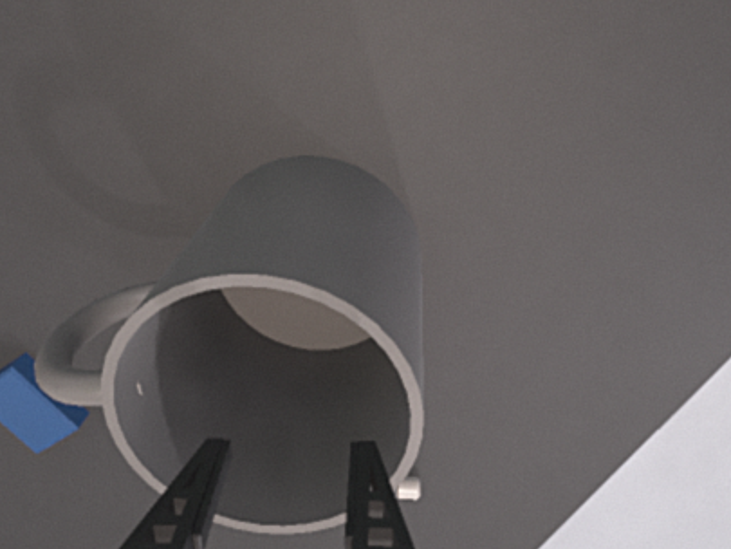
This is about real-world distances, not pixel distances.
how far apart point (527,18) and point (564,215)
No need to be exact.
7 centimeters
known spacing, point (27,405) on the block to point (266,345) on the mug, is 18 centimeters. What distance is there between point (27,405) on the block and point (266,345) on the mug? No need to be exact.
18 centimeters
